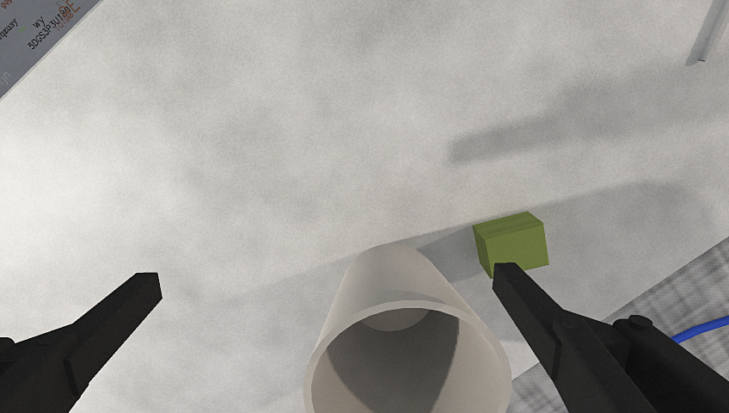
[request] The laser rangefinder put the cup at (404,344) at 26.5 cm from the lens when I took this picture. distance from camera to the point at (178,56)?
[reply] 22.8 cm
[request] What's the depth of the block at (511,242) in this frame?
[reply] 23.9 cm
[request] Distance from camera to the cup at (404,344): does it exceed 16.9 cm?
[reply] yes
